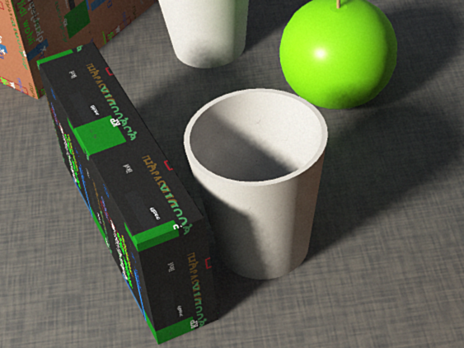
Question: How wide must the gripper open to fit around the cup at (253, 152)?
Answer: 2.8 in

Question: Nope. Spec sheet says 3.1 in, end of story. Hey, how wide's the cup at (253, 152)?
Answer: 3.1 in

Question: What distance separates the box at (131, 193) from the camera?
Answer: 22.6 in

